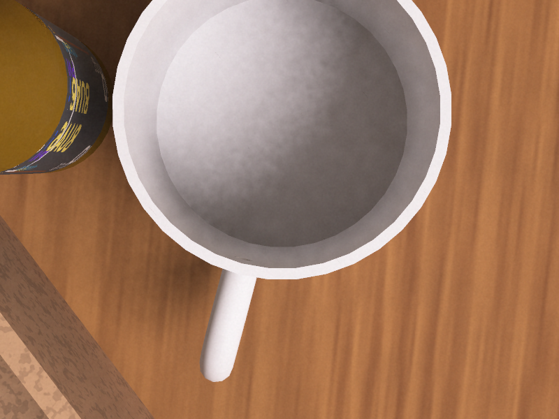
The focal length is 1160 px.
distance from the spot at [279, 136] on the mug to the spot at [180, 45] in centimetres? 4.5
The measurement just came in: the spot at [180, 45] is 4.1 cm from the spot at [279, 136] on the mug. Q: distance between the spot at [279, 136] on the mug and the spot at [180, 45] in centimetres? 4.1
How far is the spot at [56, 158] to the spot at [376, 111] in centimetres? 10.1
